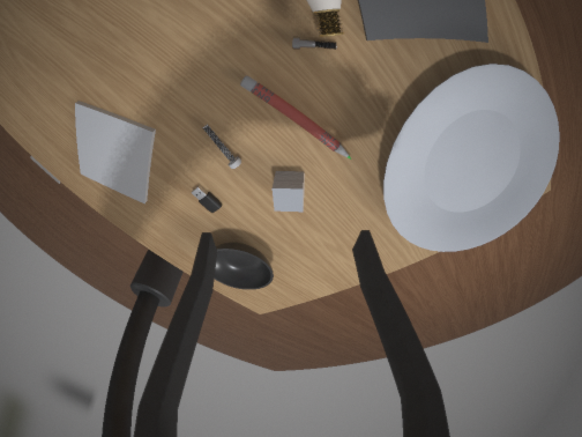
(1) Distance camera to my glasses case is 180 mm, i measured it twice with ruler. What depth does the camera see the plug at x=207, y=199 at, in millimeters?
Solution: The camera is 236 mm from the plug at x=207, y=199.
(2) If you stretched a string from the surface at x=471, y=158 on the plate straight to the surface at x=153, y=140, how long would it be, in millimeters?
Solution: I get 291 mm.
